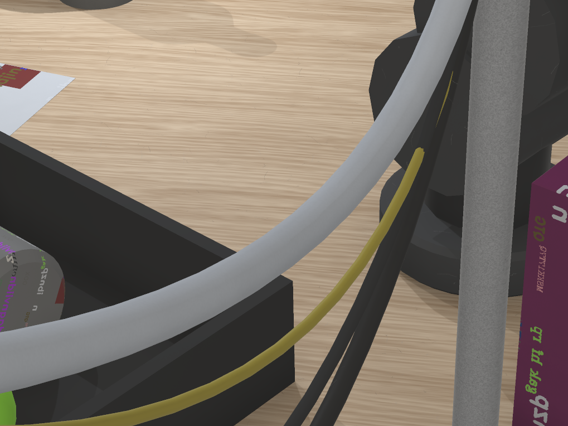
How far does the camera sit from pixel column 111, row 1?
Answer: About 1.366 meters from the camera.
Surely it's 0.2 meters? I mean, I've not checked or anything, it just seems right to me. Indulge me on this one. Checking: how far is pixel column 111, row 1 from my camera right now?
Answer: 1.366 meters.
